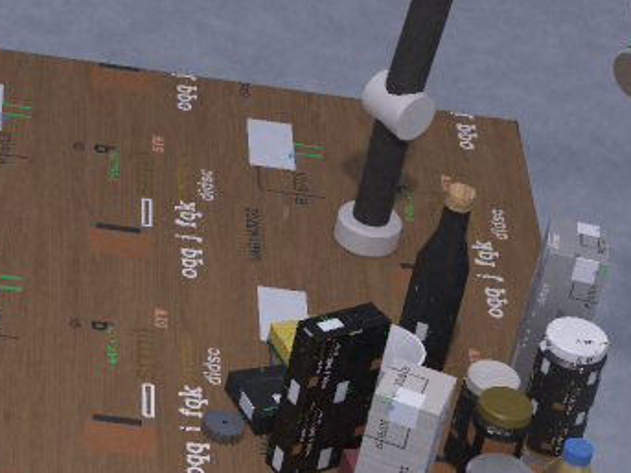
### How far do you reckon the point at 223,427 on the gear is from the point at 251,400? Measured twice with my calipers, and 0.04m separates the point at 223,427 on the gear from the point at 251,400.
From what you told me, 0.04m.

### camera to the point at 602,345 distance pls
Depth: 2.67m.

